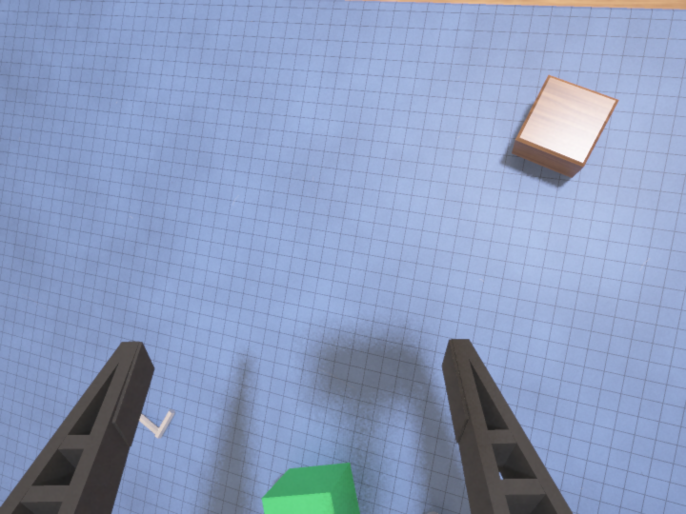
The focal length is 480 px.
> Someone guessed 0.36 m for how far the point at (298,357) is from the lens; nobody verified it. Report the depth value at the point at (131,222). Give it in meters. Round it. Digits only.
0.31
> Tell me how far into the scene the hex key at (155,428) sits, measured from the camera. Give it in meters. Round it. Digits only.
0.3
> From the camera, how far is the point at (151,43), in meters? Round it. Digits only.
0.31
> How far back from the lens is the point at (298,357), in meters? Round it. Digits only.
0.28
